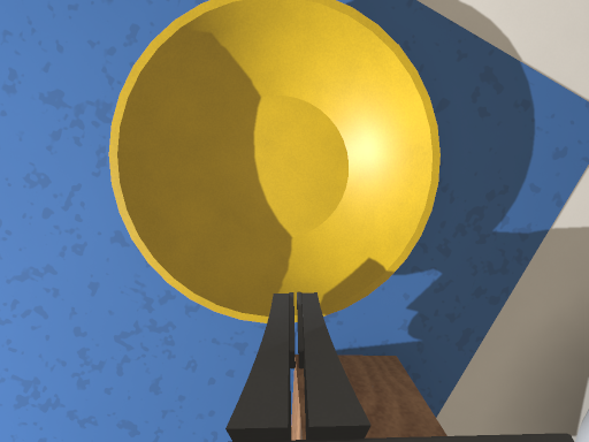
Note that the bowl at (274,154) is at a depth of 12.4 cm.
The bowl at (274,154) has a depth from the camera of 12.4 cm.
